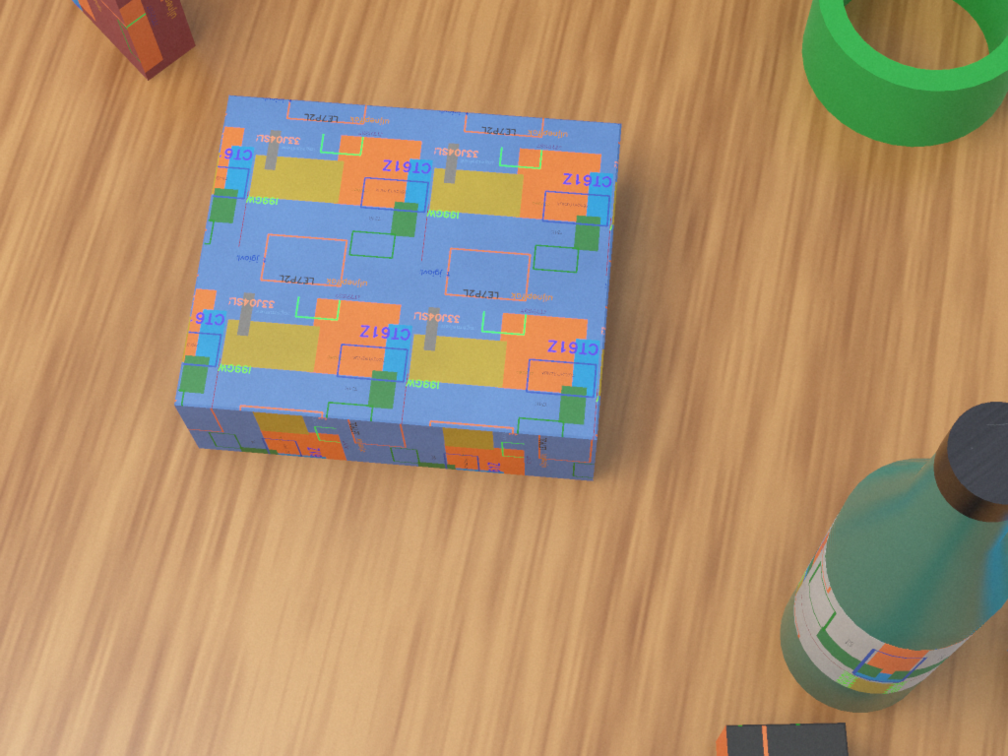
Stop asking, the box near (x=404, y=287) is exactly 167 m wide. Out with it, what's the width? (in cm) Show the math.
167 m can't be right, so I'll go by the picture.
Depth ≈ 67.8 cm
Edge pixels: (197, 270), (607, 302)
Span in pixels = sqrt((607 - 197)^2 + (302 - 270)^2) = 411 px
Focal length ≈ 1680 px
Real span = depth * span in pixels / focal length = 67.8 * 411 / 1680 = 16.6 cm
